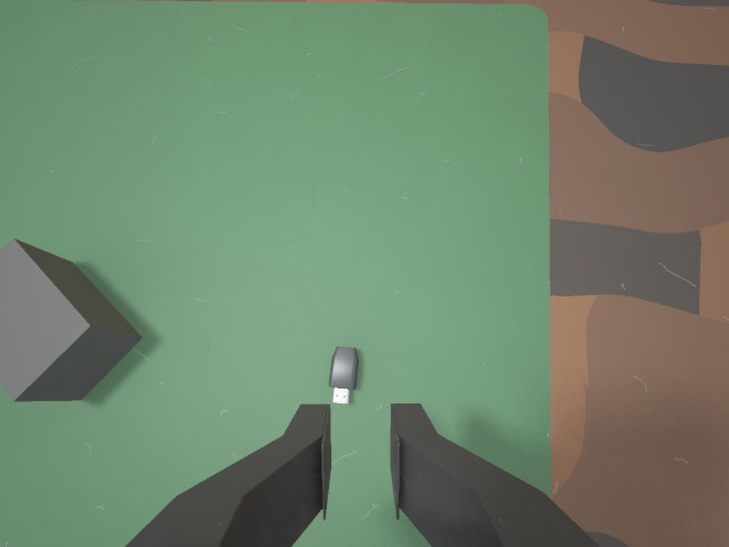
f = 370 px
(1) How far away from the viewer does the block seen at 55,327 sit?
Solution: About 172 millimeters
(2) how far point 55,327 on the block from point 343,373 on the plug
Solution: About 134 millimeters
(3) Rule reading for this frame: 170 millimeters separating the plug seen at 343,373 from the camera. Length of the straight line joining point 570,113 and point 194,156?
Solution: About 219 millimeters
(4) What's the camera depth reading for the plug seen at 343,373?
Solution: 170 millimeters
